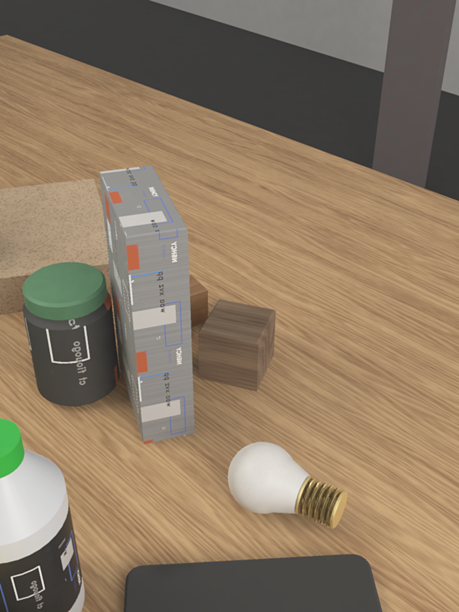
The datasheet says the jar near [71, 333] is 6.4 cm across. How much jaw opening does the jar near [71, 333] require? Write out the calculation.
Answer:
True span = 6.4 cm, as given
There's nothing to calculate: the width is 6.4 cm.
